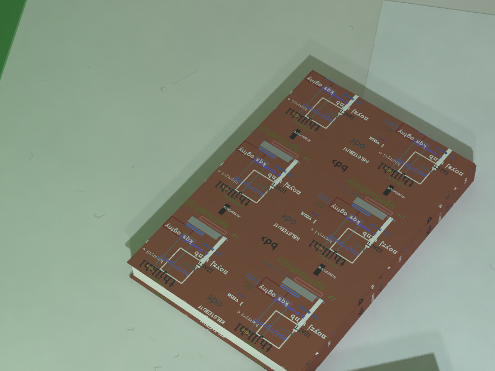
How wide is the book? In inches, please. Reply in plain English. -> I'd say 4.9in.
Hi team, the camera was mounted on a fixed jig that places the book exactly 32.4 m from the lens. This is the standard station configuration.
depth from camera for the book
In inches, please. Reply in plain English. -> That 32.4 m doesn't fit this picture. I'd estimate 32.4in.
